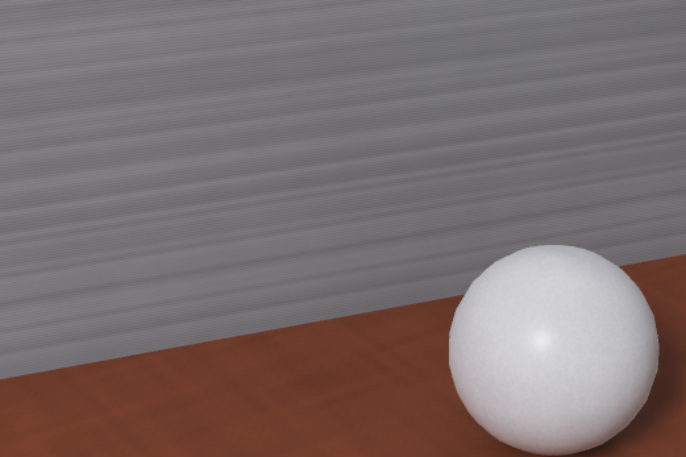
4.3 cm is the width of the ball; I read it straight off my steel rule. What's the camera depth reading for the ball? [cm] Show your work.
True size = 4.3 cm (your figure)
Opposite edges: (449, 350), (659, 350)
Size in pixels = 659 - 449 = 210 px
Focal length ≈ 1700 px
Distance = focal length · true size / size in pixels = 1700 · 4.3 / 210 = 34.8 cm
